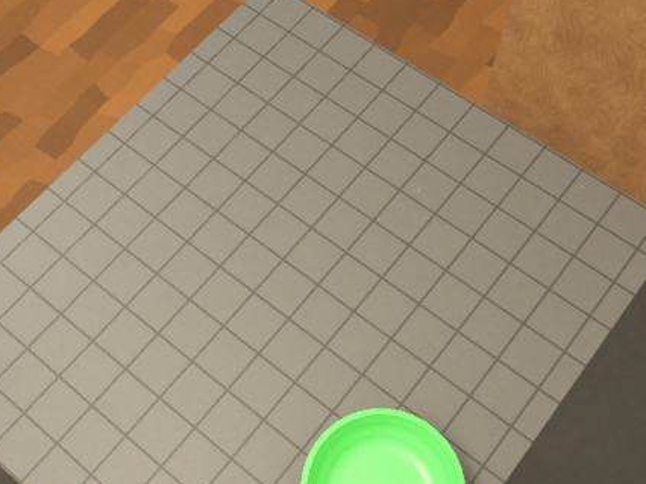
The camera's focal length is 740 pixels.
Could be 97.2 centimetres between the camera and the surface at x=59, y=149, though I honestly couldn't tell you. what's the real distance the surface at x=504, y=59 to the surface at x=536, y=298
50.5 centimetres
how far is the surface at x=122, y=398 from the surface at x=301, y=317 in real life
10.7 centimetres
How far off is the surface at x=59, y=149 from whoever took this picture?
134.5 centimetres
